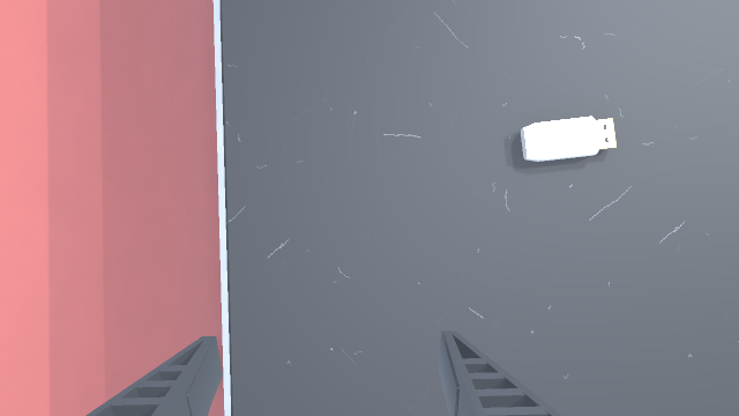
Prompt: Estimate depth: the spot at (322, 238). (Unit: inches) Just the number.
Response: 8.9

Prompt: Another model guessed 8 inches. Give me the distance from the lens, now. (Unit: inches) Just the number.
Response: 8.9

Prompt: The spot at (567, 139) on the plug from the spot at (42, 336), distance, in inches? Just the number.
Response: 23.1

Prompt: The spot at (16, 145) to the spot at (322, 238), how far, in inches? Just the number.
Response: 18

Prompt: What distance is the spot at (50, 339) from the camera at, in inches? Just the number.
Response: 20.3

